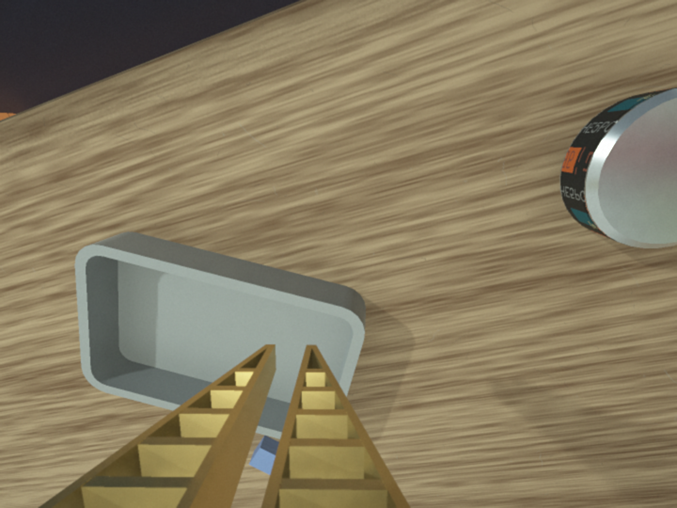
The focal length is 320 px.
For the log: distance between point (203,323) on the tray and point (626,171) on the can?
Looks like 11.9 inches.
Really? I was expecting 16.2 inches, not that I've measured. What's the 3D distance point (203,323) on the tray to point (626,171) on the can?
11.9 inches or so.
